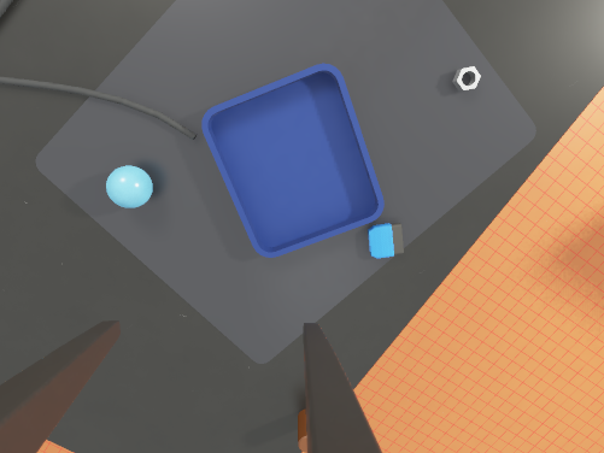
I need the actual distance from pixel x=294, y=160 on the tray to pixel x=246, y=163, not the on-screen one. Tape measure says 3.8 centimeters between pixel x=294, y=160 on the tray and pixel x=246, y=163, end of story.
3.8 centimeters

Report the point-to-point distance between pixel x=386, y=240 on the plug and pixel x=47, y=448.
116.9 centimeters

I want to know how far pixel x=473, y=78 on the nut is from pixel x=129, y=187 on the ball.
26.5 centimeters

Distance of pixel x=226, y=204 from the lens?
30.3 centimeters

